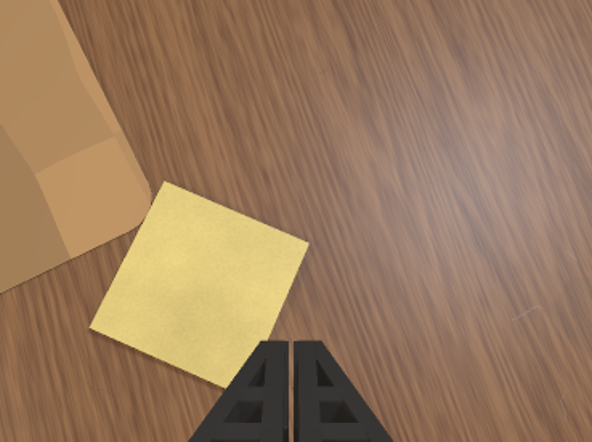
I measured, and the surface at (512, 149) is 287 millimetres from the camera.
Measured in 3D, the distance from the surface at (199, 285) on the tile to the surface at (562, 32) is 223 millimetres.
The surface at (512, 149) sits 287 millimetres from the camera.
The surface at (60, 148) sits 274 millimetres from the camera.
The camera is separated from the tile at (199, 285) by 259 millimetres.
